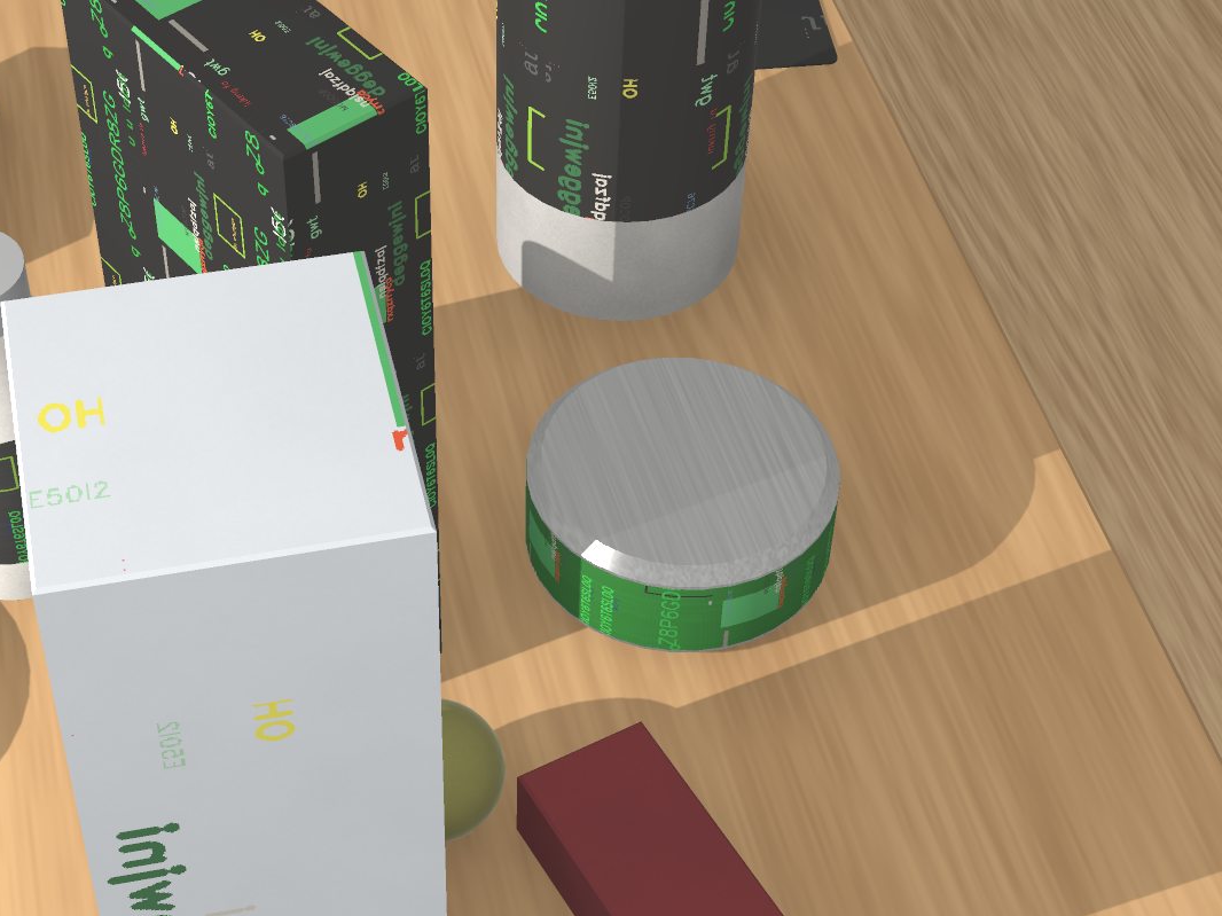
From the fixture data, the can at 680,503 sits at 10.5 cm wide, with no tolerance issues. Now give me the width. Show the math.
Physical size ≈ 10.5 cm (from the question)
Answer: 10.5 cm
